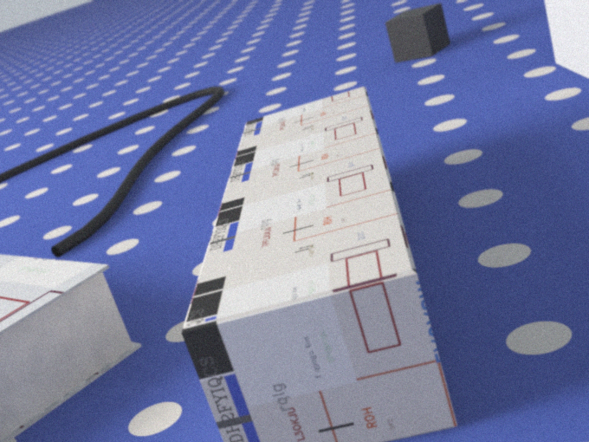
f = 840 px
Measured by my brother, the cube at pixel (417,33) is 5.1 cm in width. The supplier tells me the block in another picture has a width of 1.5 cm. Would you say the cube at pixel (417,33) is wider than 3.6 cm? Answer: Yes
